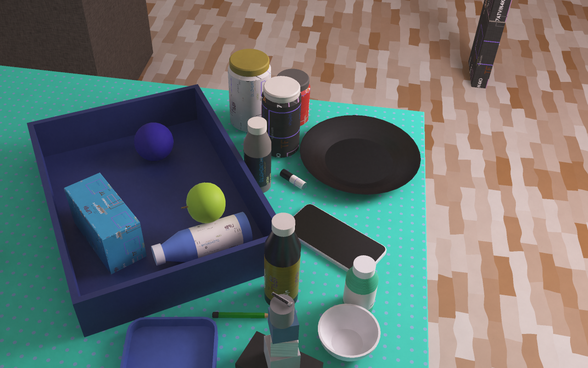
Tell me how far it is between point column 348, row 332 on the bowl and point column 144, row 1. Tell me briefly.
Just about 1964 mm.
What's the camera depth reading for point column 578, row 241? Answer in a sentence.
Point column 578, row 241 sits about 1959 mm away.
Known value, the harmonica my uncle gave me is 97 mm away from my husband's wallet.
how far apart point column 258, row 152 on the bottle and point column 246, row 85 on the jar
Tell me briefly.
160 mm or so.
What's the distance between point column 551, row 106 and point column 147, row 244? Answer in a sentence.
It's about 1982 mm.
